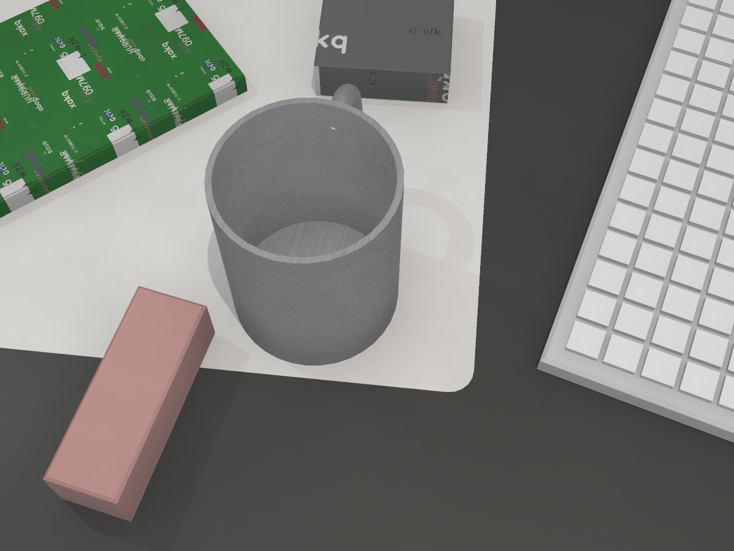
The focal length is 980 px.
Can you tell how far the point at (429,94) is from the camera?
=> 57 centimetres.
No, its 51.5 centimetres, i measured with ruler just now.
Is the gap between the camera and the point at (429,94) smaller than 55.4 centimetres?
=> Yes.
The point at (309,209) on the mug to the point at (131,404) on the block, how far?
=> 12.8 centimetres.
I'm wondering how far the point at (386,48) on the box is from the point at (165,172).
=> 13 centimetres.
